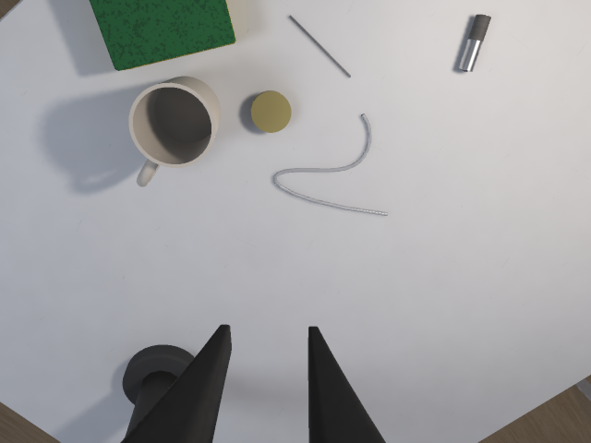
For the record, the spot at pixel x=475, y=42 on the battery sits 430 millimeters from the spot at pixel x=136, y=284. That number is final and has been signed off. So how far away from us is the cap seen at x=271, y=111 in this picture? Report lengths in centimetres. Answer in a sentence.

The range from the camera to the cap seen at x=271, y=111 is 40.7 cm.

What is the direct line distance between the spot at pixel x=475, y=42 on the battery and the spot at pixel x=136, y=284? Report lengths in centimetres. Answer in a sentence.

Measured point to point, the spot at pixel x=475, y=42 on the battery and the spot at pixel x=136, y=284 are 43 cm apart.

